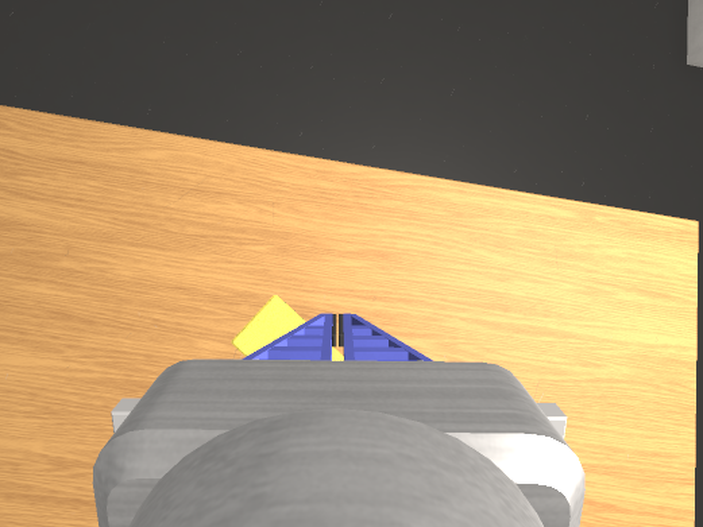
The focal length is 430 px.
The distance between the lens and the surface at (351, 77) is 1.25 metres.
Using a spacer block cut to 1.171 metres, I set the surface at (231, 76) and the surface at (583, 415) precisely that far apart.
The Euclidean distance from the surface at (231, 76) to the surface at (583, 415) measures 1.171 metres.
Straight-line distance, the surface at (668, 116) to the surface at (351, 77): 1.001 metres.
